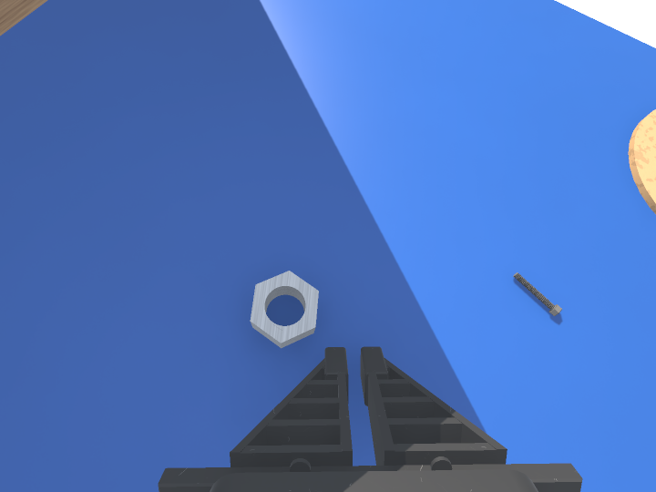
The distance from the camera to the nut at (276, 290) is 0.17 metres.
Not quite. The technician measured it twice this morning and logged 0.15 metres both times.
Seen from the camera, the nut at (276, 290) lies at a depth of 0.15 metres.
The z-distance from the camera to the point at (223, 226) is 0.17 metres.
